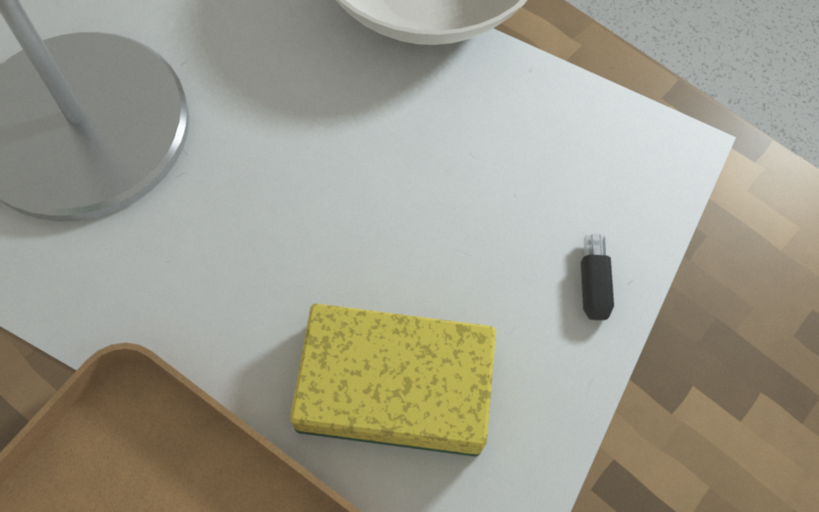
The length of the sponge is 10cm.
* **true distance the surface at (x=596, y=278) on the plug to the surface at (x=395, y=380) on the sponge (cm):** 13.3
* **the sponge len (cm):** 10
